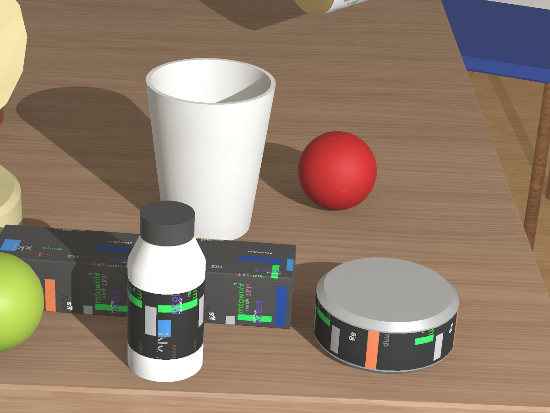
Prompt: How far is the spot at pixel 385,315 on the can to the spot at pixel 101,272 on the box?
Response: 17.3 centimeters

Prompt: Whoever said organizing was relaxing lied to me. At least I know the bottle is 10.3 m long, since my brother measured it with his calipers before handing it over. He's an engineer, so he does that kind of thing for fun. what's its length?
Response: It looks closer to 10.3 centimeters, so I'd double-check that 10.3 m.

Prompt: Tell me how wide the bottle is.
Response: 4.3 centimeters

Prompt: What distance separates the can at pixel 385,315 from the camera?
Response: 75.5 centimeters

